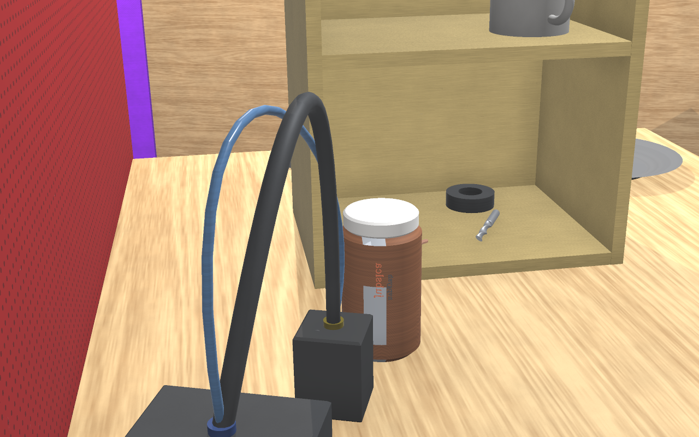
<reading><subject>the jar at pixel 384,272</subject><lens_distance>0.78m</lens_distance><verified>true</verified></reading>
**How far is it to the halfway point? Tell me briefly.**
That would be 0.39m.

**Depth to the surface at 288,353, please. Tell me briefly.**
The camera is separated from the surface at 288,353 by 0.837m.

